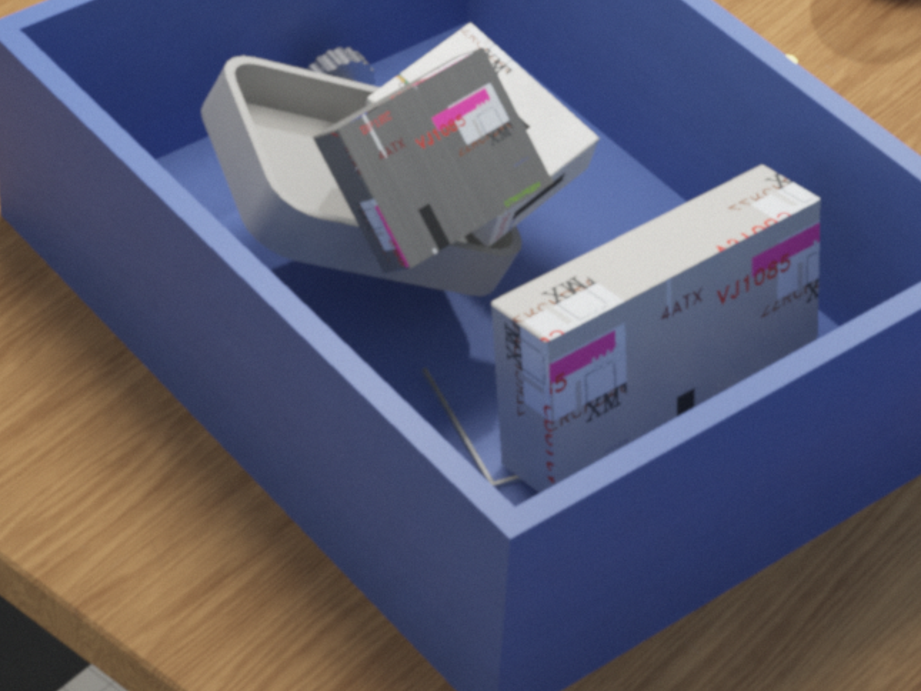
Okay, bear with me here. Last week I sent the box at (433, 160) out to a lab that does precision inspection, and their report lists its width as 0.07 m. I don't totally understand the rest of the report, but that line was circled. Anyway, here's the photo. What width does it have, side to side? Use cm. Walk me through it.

Real size ~ 7.0 cm (your figure)
There's nothing to calculate: the width is 7.0 cm.
